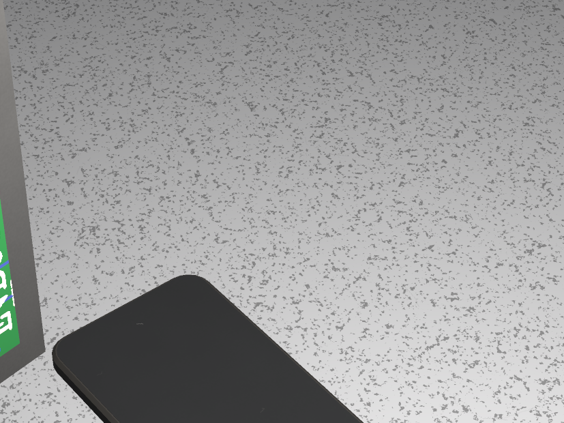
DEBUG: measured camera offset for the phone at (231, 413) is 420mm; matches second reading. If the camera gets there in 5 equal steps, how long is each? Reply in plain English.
That comes to 84mm.
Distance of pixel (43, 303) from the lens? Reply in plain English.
It's 458mm away.
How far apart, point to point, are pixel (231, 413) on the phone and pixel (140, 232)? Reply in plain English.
It comes to 86mm.
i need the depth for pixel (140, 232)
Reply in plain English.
It's 483mm away.
